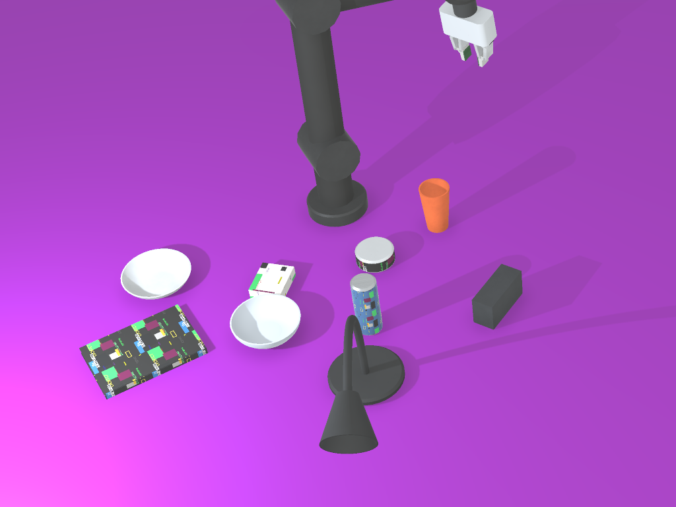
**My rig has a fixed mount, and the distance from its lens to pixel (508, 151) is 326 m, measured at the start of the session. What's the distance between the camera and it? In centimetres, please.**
It looks closer to 326 centimetres, so I'd double-check that 326 m.

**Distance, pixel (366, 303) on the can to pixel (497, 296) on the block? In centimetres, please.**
26 centimetres

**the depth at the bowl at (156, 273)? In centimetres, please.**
309 centimetres

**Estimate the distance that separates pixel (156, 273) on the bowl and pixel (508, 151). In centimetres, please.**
86 centimetres

